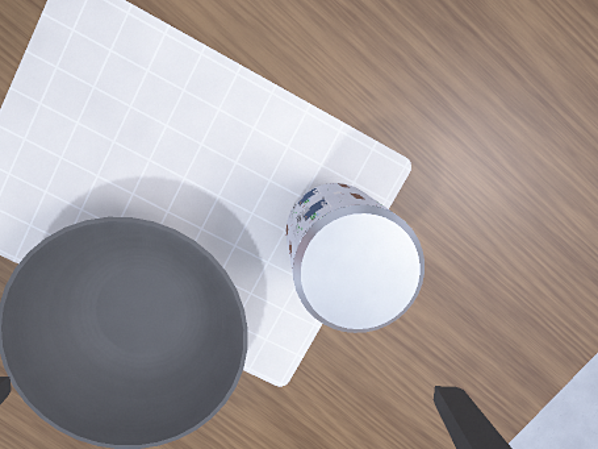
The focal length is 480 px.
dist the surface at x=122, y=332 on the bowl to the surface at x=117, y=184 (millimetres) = 115
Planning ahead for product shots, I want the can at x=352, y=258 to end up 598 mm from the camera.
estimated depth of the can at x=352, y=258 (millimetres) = 264
